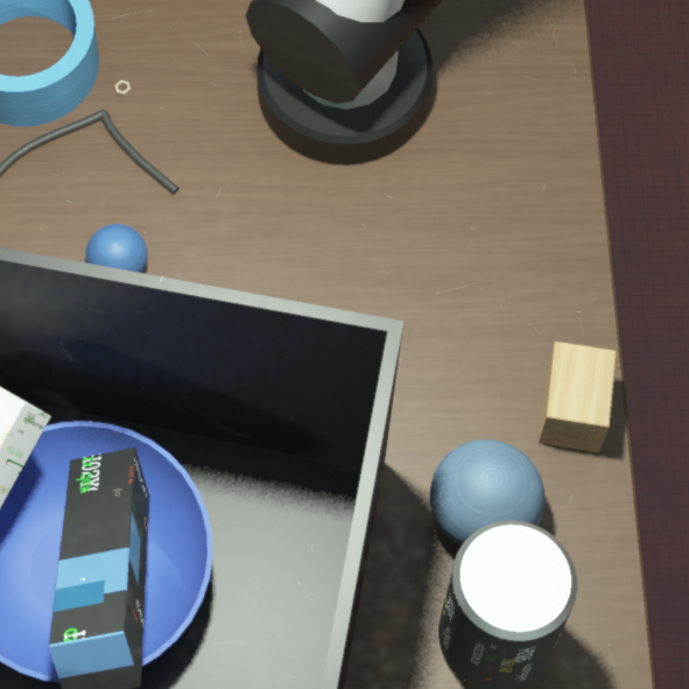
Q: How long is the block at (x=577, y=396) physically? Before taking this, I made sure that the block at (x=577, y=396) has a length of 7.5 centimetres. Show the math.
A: Real size ≈ 7.5 cm (your figure)
So the length is 7.5 cm.
